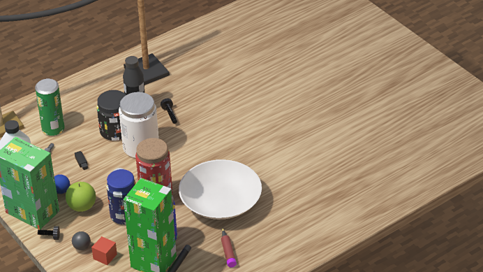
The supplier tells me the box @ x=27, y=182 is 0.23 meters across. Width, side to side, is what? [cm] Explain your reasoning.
Actual span = 23.0 cm (as stated)
Answer: 23.0 cm
